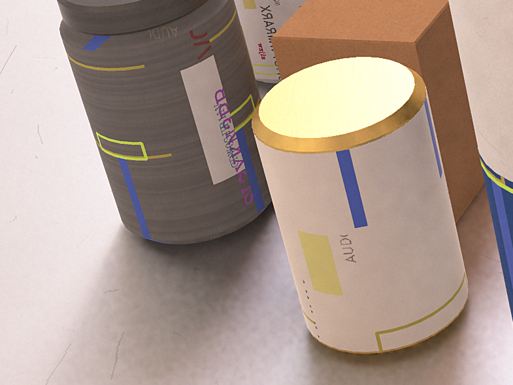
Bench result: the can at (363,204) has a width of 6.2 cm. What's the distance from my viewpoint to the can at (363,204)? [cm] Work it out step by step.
Real size ~ 6.2 cm, as given
Endpoints: (279, 228), (446, 184)
Size in pixels = sqrt((446 - 279)**2 + (228 - 184)**2) = 173 px
Focal length ~ 1900 px
Distance = focal length * real size / size in pixels = 1900 * 6.2 / 173 = 68.1 cm
